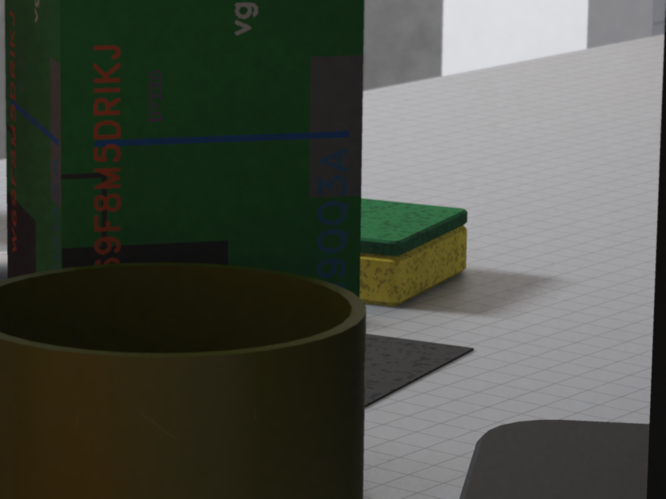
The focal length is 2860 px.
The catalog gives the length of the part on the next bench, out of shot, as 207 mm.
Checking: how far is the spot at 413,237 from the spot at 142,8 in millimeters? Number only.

477

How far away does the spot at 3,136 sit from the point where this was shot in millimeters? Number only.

4296

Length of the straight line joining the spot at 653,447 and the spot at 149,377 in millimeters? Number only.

242

